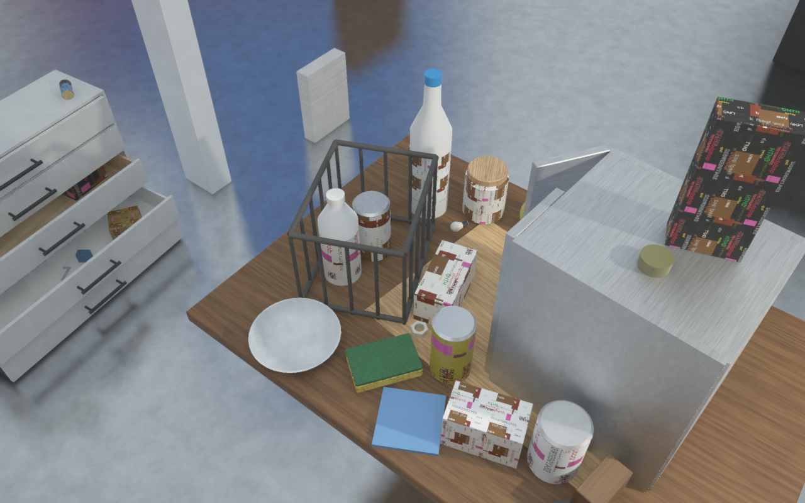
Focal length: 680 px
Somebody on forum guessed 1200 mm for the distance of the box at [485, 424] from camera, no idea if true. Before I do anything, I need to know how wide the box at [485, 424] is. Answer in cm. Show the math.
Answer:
Distance ≈ 93.2 cm
Edge pixels: (445, 412), (524, 436)
Apparent size = √((524 − 445)² + (436 − 412)²) = 83 px
Actual size = distance × apparent size / focal length = 93.2 × 83 / 680 = 11.4 cm
